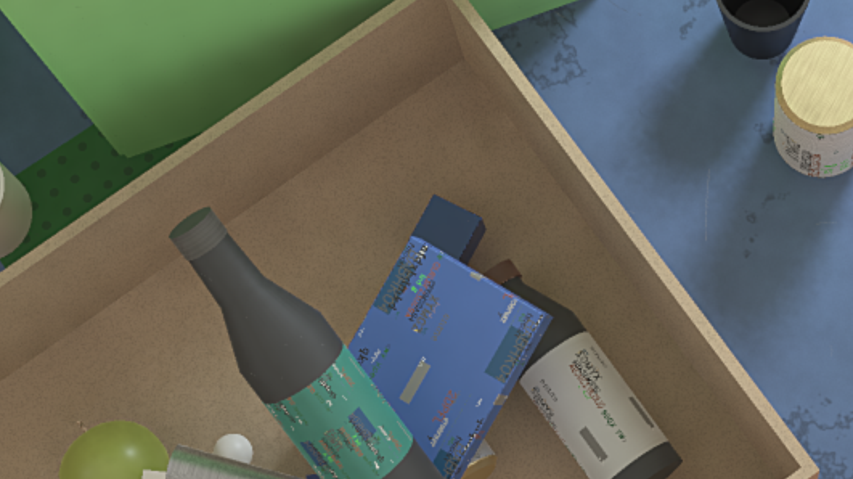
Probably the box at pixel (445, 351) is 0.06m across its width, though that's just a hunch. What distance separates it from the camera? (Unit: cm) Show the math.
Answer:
Real size: about 10.5 cm
Edge pixels: (364, 321), (503, 401)
Apparent size = sqrt((503 - 364)^2 + (401 - 321)^2) = 160 px
Focal length: about 2900 px
Depth = focal length * real size / apparent size = 2900 * 10.5 / 160 = 190.3 cm
